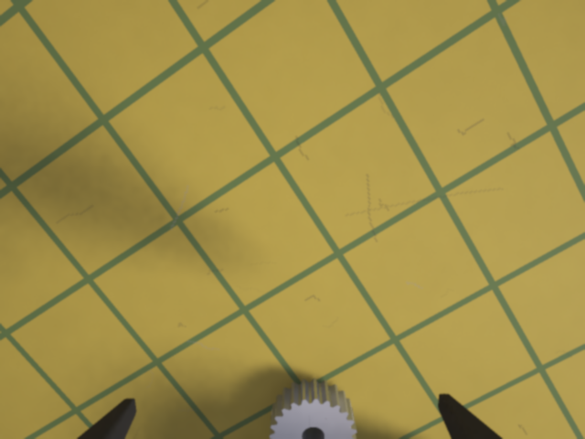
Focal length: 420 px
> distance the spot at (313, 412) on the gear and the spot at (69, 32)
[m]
0.169 metres
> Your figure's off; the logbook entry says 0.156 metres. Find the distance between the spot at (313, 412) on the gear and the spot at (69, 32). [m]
0.156 metres
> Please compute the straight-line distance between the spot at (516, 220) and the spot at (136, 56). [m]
0.142 metres
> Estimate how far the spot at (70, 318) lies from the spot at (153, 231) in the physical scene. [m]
0.049 metres
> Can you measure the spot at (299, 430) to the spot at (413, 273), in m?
0.073 metres
